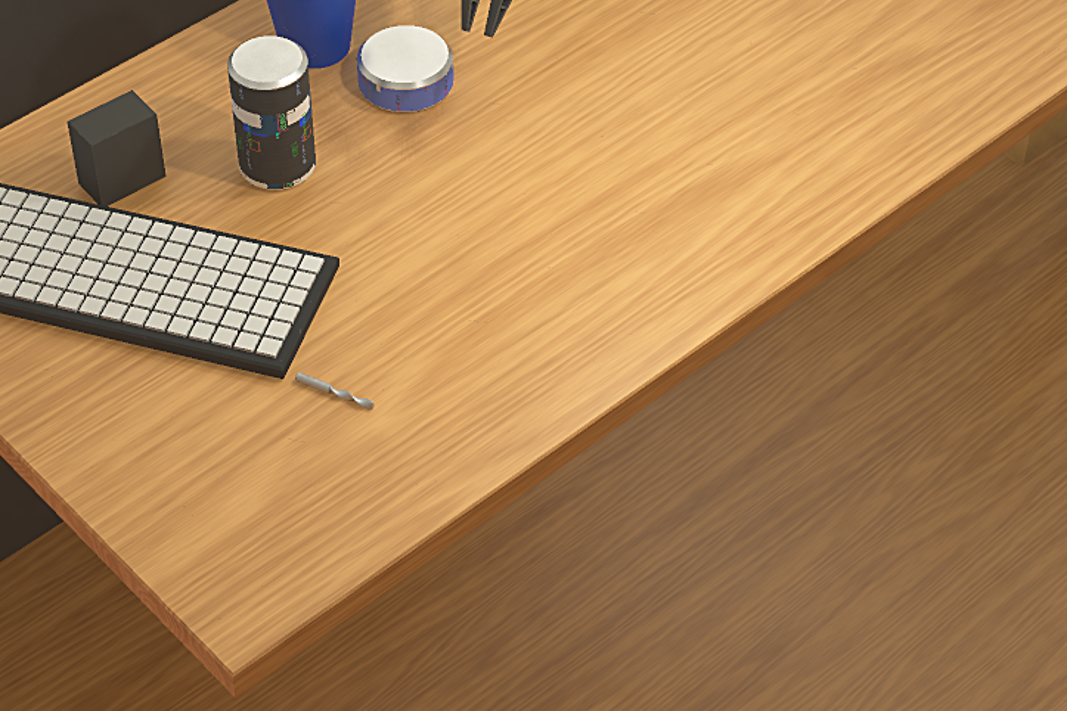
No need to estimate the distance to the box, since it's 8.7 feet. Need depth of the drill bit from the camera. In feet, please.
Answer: 8.2
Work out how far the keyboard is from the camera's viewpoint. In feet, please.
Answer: 8.5
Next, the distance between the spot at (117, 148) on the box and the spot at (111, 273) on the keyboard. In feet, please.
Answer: 0.5
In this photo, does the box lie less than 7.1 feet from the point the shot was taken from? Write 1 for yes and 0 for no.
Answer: 0
